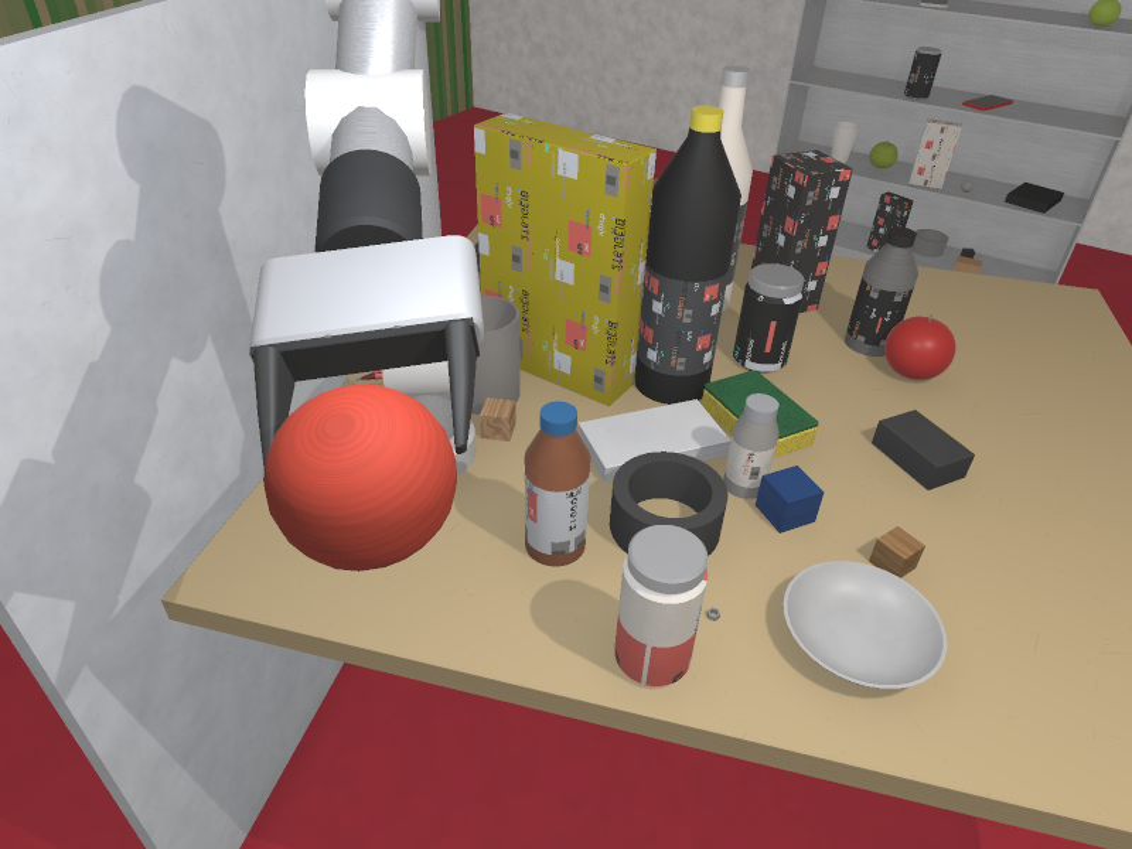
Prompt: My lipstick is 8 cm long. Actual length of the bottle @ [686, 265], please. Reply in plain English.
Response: The longest visible dimension of the bottle @ [686, 265] is 31 cm.

